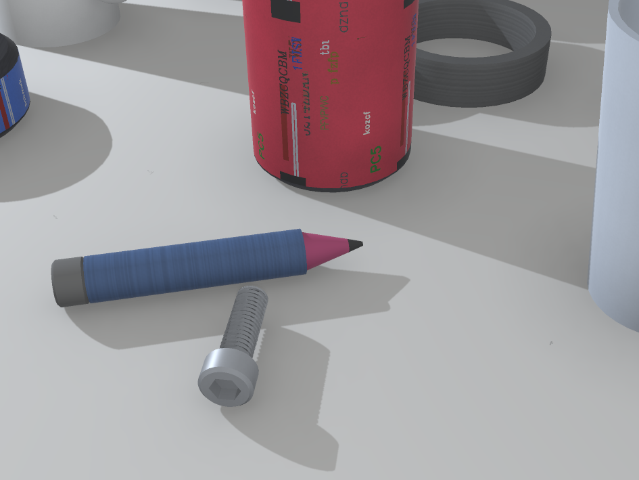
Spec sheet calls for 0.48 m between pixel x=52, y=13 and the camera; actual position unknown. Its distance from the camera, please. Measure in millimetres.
503 millimetres
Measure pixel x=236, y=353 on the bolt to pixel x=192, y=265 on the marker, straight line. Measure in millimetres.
54 millimetres
